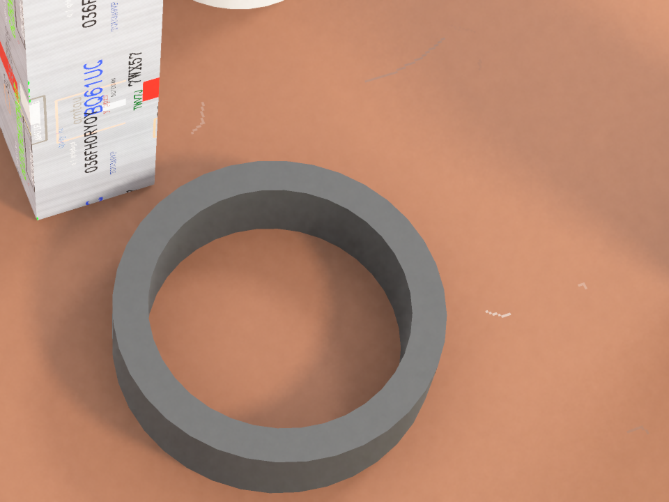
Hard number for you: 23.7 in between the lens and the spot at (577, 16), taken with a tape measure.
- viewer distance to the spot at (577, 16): 23.7 in
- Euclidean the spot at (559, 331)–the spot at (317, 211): 3.1 in
